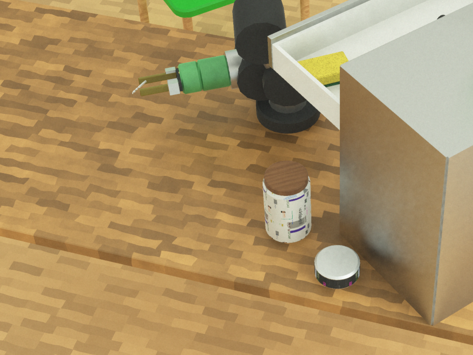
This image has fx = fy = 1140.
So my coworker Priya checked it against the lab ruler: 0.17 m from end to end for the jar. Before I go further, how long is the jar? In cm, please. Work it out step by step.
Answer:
Real span: about 17.0 cm (as stated)
So the length is 17.0 cm.
